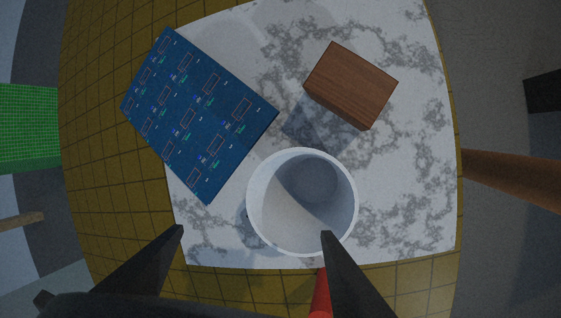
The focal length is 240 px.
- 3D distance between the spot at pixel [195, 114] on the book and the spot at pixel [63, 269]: 177.2 centimeters
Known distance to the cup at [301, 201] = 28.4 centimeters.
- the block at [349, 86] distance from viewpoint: 19.7 centimeters
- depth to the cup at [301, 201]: 28.4 centimeters
